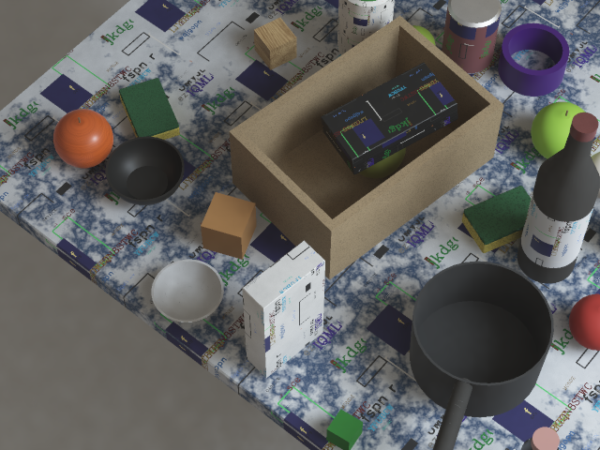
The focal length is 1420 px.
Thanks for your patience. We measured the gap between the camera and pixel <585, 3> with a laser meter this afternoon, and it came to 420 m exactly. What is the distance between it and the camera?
About 2.1 m, going by the photo. Is 420 m a typo?
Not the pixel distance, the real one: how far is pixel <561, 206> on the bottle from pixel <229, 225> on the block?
About 0.43 m, straight-line.
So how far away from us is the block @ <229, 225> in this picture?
About 1.83 m.
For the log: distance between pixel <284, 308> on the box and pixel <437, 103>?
0.37 m
